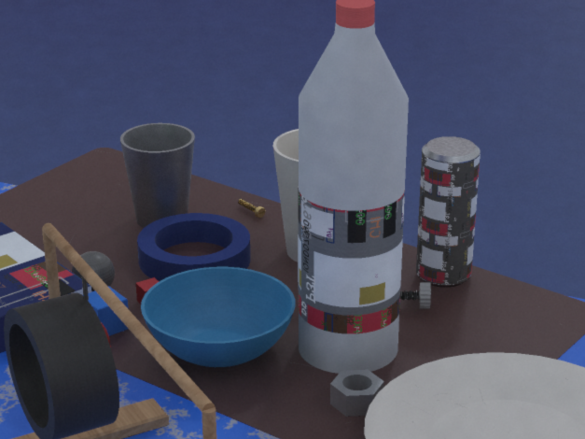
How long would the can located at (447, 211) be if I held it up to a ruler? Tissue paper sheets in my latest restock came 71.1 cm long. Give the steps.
Depth ≈ 135.0 cm
Edge pixels: (442, 287), (452, 137)
Size in pixels = sqrt((452 - 442)^2 + (287 - 137)^2) = 150 px
Focal length ≈ 1460 px
Actual size = depth * size in pixels / focal length = 135.0 * 150 / 1460 = 13.9 cm
